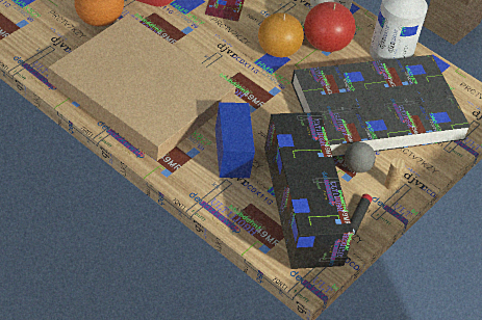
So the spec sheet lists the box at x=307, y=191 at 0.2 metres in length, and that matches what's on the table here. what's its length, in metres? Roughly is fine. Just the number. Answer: 0.2
